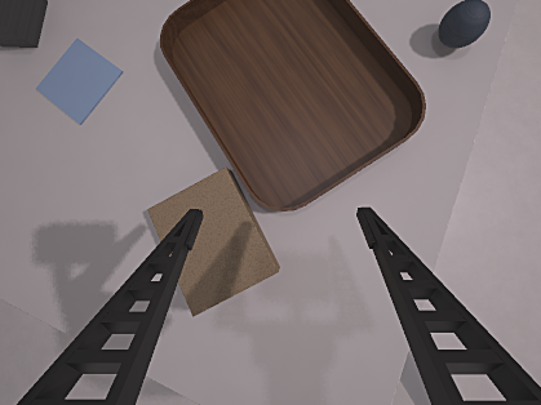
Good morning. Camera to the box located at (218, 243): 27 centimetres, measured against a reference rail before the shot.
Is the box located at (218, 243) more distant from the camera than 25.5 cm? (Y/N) Y
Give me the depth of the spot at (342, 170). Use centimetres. 28.2 cm.
